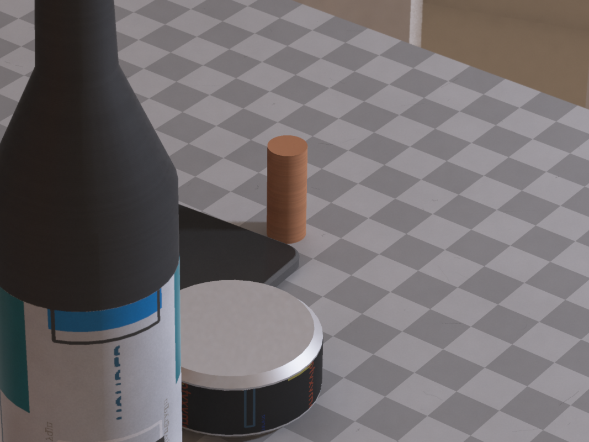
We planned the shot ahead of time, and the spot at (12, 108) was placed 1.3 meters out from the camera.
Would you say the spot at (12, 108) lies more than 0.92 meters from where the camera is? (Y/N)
Y

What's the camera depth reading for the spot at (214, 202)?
1.228 meters

